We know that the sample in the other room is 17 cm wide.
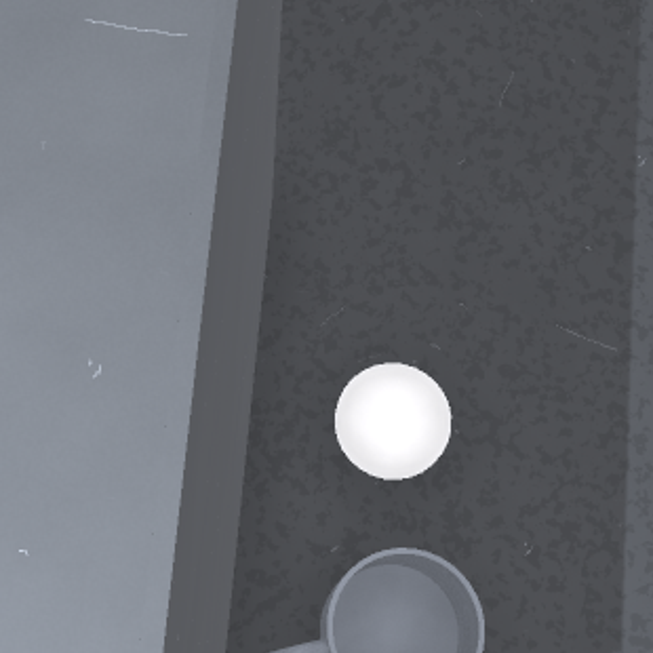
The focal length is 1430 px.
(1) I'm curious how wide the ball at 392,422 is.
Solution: 6.5 cm.
